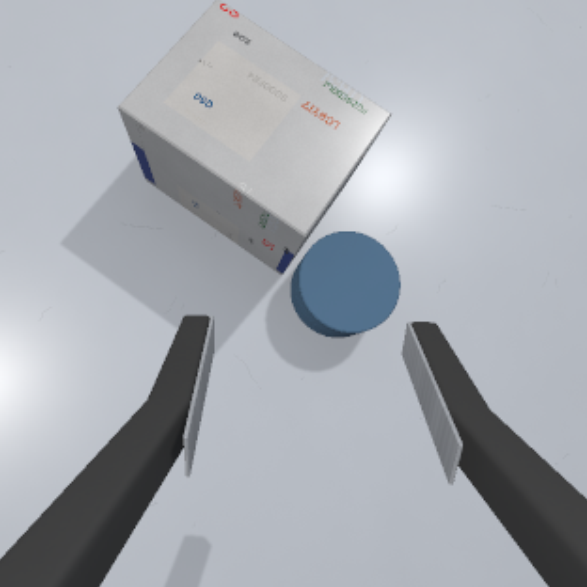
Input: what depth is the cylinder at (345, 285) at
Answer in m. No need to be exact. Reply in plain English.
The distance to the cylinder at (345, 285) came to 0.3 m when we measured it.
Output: The z-distance from the camera to the cylinder at (345, 285) is 0.3 m.
